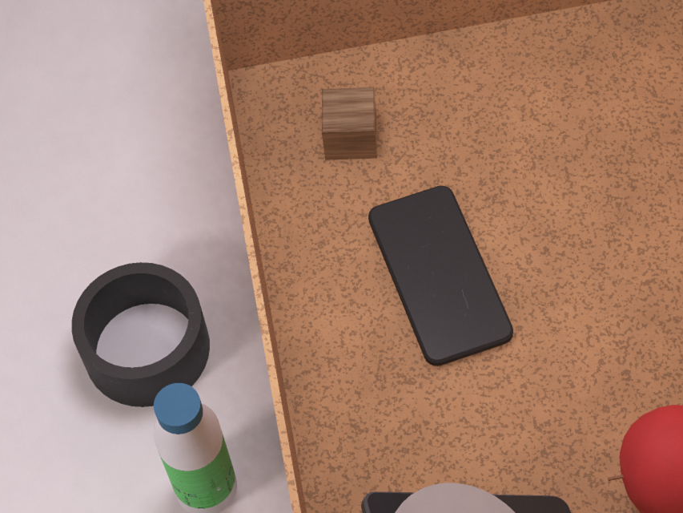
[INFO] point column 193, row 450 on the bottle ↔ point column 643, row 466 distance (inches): 11.6
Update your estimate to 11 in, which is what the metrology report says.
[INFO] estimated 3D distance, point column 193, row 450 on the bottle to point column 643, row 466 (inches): 11
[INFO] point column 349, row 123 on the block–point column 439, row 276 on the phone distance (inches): 5.2
